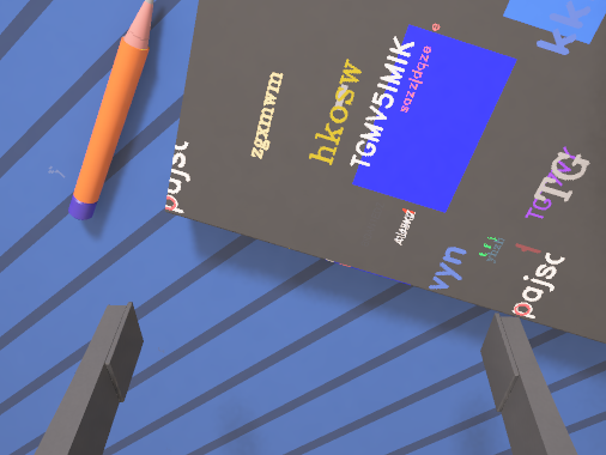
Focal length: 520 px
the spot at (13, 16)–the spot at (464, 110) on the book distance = 0.14 m
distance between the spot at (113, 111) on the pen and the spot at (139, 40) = 0.025 m
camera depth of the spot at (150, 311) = 0.216 m
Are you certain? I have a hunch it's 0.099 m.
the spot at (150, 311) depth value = 0.216 m
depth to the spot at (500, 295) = 0.168 m
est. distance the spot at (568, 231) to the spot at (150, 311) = 0.159 m
